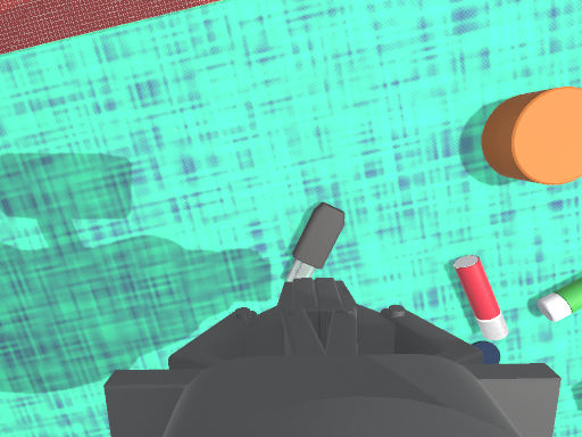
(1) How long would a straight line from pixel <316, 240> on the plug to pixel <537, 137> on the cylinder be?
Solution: about 11.7 cm
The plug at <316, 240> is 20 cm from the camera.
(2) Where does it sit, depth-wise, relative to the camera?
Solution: 20 cm
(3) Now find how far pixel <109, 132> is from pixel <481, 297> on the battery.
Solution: about 22.2 cm
